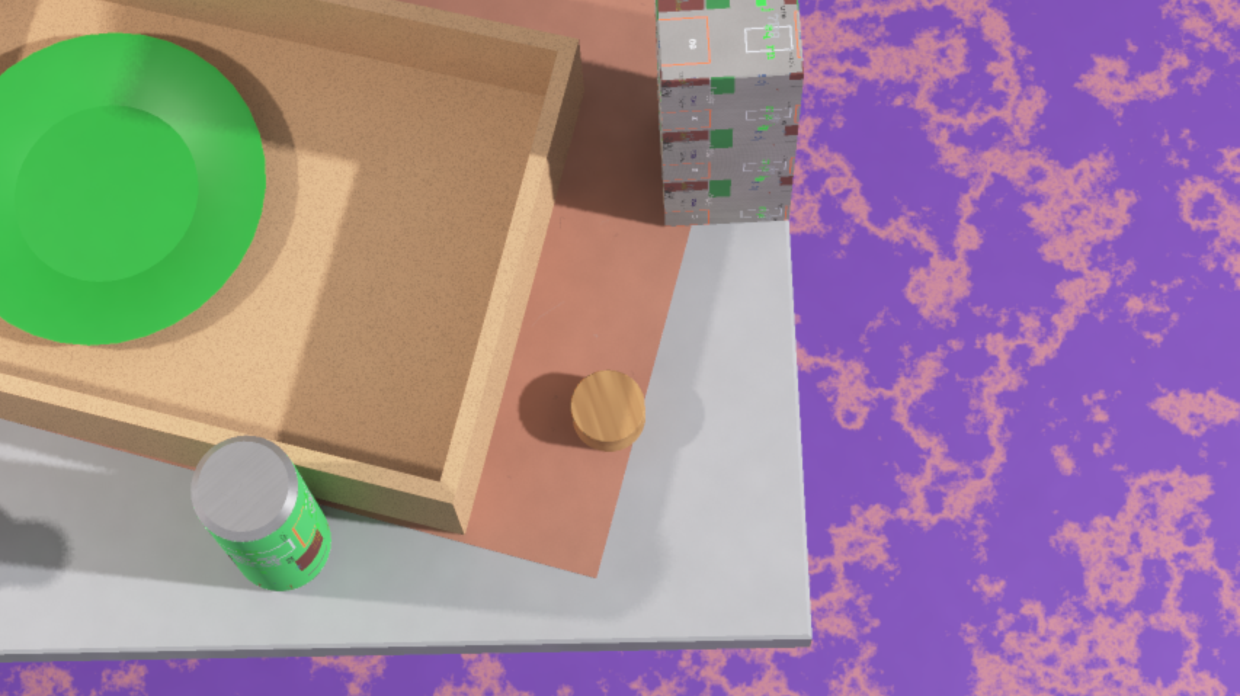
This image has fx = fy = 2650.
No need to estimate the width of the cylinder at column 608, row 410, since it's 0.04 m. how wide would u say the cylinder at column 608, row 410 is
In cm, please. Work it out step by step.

Physical size = 4.0 cm, as given
Answer: 4.0 cm
